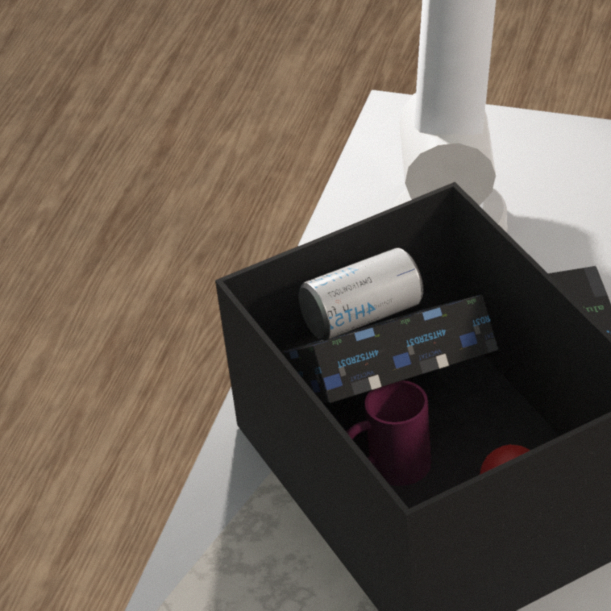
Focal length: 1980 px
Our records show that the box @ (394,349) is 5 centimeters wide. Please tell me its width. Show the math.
Physical size ~ 5.0 cm (given)
Answer: 5.0 cm
